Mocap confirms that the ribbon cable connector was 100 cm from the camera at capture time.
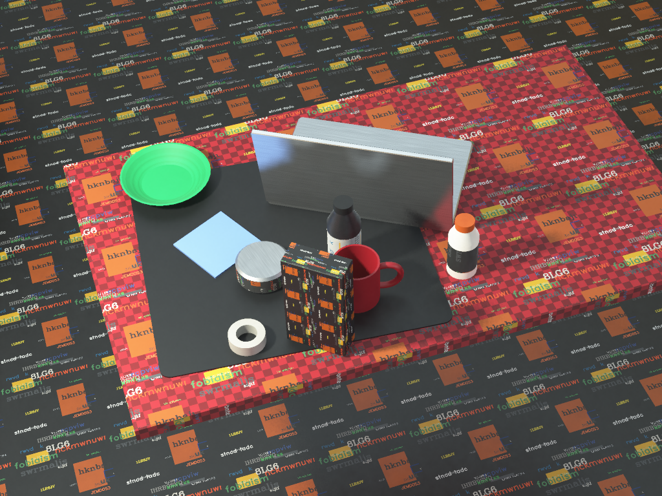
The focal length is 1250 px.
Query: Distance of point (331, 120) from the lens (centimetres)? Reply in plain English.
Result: It's 219 cm away.
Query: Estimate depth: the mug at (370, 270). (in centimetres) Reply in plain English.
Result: About 191 cm.
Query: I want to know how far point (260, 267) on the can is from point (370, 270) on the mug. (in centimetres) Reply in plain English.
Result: Looks like 17 cm.
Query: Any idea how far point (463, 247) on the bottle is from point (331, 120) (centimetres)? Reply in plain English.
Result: Estimated: 43 cm.
